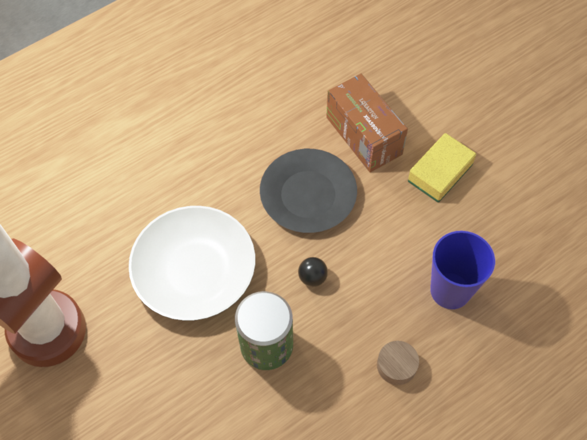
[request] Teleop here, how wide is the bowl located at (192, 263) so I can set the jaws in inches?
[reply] Approx. 7.1 in
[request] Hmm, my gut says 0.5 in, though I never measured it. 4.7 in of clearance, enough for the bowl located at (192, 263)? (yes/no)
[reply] No
